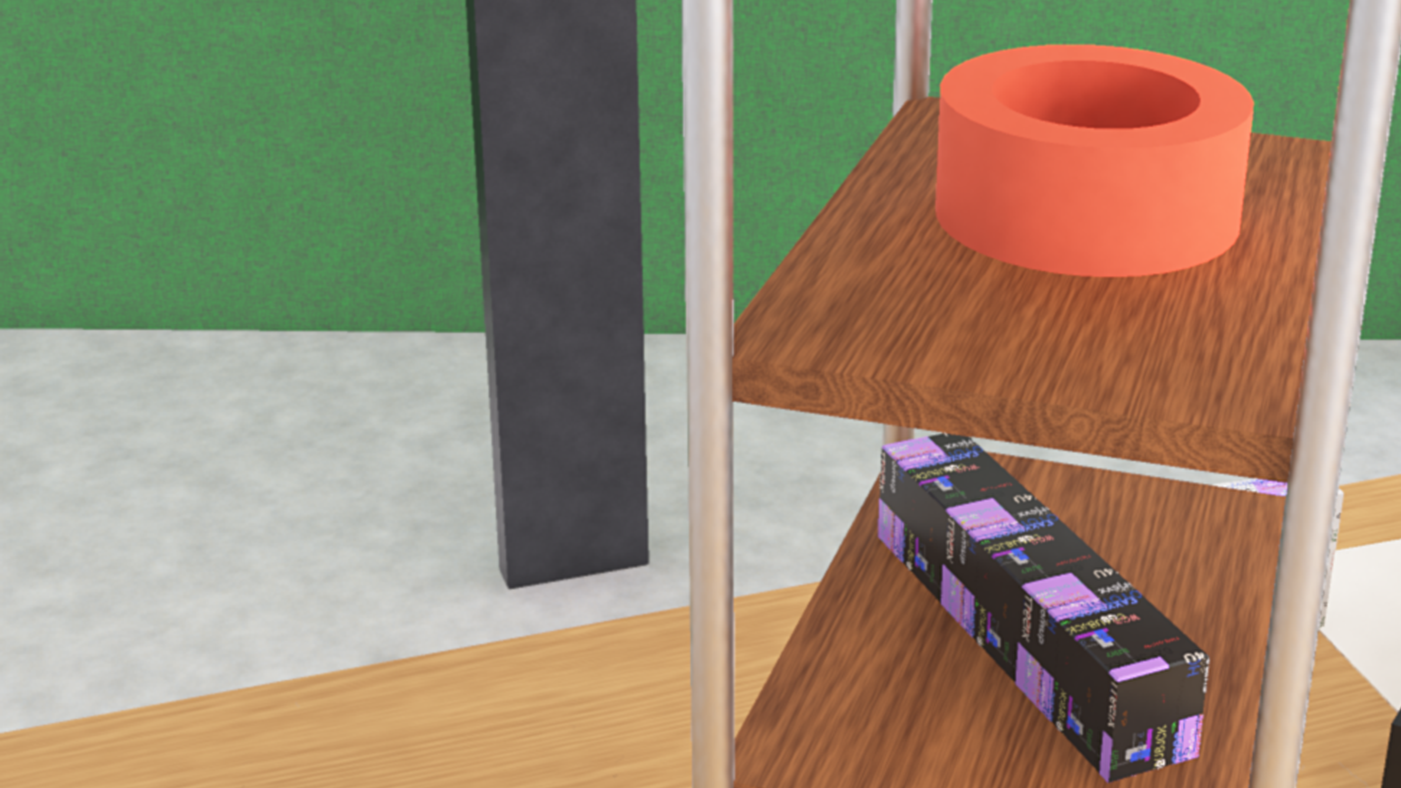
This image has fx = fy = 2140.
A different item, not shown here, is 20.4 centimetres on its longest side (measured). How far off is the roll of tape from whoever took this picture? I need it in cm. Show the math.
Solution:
True size ≈ 10.9 cm
Edge pixels: (938, 152), (1245, 169)
Size in pixels = sqrt((1245 - 938)^2 + (169 - 152)^2) = 307 px
Depth = focal length * true size / size in pixels = 2140 * 10.9 / 307 = 76.0 cm
